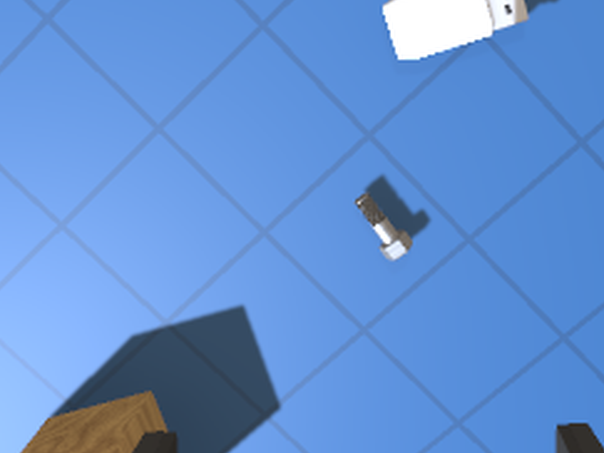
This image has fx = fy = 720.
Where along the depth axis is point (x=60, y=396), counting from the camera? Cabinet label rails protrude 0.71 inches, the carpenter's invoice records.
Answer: 11.3 inches
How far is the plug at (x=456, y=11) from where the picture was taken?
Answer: 8.4 inches
